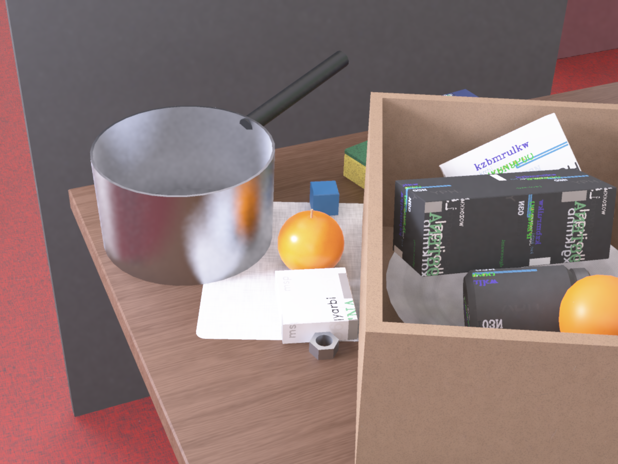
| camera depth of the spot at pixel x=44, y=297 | 200.8 cm. |
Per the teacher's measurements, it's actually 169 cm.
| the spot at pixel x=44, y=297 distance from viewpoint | 169 cm. |
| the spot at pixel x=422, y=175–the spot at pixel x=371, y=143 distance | 12.8 cm. |
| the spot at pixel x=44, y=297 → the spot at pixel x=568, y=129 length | 109.9 cm. |
